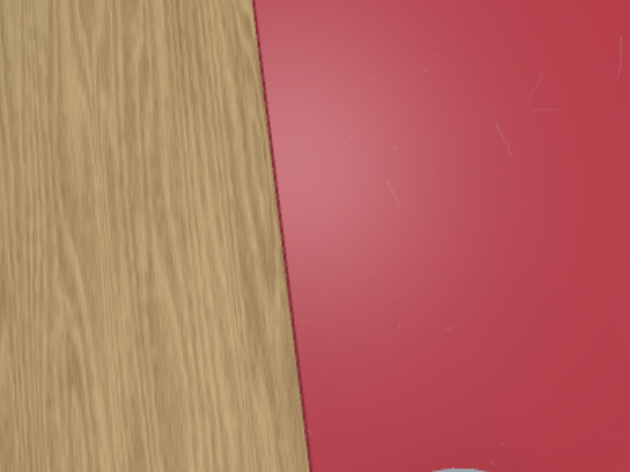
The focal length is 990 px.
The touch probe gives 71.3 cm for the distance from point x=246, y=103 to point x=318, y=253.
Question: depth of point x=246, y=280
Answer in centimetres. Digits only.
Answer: 106.6

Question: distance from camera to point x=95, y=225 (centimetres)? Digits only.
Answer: 111.3

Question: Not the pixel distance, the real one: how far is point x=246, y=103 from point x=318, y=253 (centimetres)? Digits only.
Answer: 71.3

